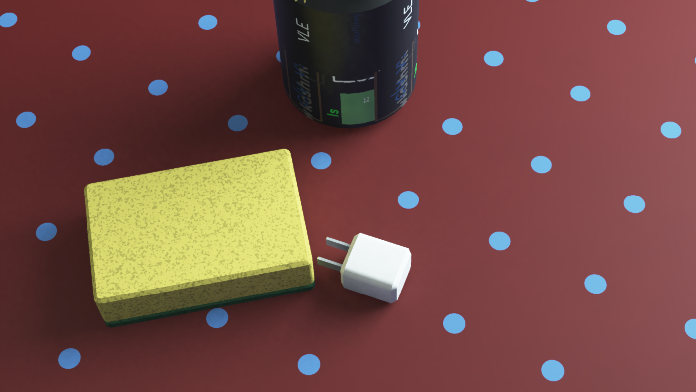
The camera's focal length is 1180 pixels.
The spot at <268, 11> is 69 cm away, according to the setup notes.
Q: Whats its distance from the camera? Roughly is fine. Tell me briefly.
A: 69 cm, as you mentioned.
